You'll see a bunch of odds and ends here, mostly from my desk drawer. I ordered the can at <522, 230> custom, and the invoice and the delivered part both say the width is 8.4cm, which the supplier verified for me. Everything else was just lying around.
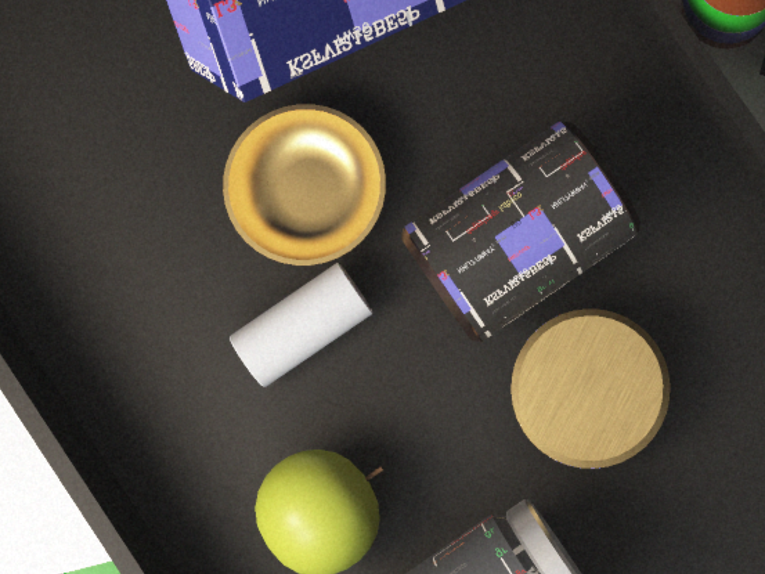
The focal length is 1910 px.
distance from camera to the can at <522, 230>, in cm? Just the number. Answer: 116.5
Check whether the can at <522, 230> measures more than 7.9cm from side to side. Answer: yes
